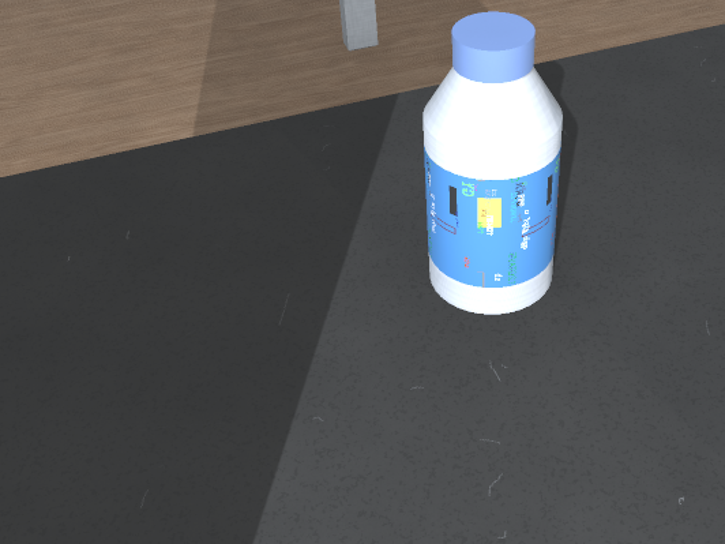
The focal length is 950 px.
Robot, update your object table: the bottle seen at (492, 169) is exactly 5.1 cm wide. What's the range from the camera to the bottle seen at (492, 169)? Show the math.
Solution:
Actual size = 5.1 cm (given)
Edges: (425, 163), (559, 163)
Apparent size = 559 - 425 = 134 px
Depth = focal length * actual size / apparent size = 950 * 5.1 / 134 = 36.2 cm
